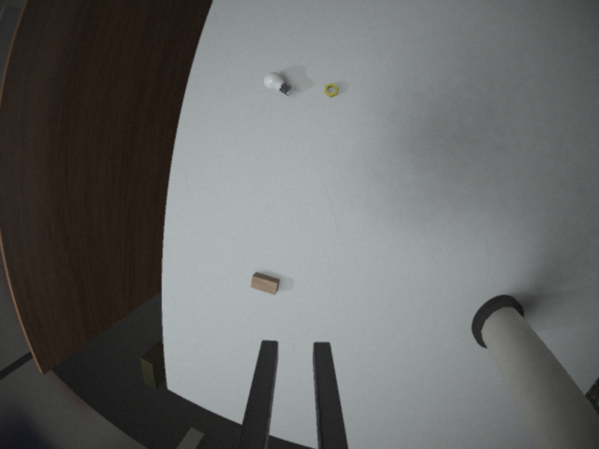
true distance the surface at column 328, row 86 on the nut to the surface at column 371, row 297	29 centimeters.
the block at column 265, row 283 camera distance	38.3 centimeters.
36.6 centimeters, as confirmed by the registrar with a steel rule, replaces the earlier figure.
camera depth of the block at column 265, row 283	36.6 centimeters.
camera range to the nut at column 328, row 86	29.7 centimeters.
